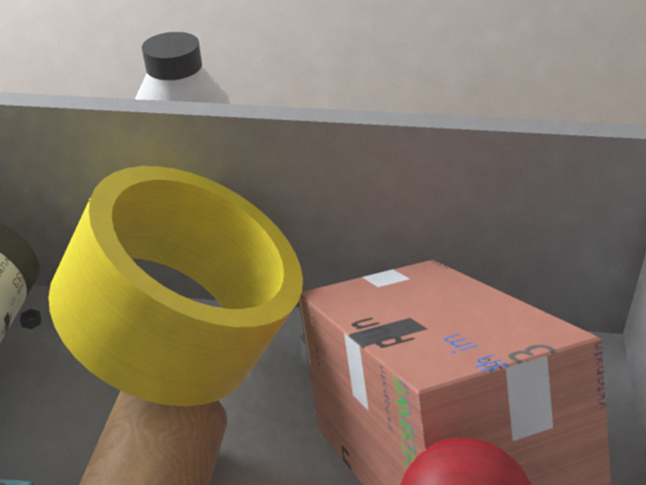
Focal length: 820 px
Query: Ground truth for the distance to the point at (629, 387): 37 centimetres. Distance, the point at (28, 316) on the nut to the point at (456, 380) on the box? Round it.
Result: Approximately 26 centimetres.
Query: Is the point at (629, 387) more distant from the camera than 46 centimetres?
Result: No.
